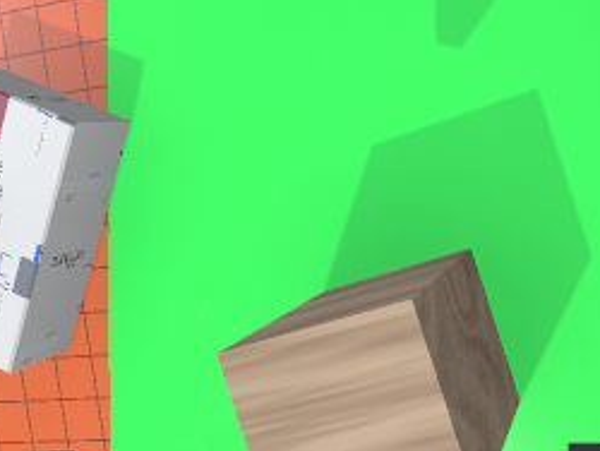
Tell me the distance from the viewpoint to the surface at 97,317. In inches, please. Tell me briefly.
About 10.5 inches from the camera.
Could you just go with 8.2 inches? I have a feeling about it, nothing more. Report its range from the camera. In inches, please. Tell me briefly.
Estimated at 10.5 inches.
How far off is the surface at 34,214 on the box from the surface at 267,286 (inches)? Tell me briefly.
Straight line: 2.7 inches.
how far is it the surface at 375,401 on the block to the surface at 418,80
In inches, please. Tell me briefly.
My estimate is 3.7 inches.
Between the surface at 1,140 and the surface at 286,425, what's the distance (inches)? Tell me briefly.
Straight line: 5 inches.
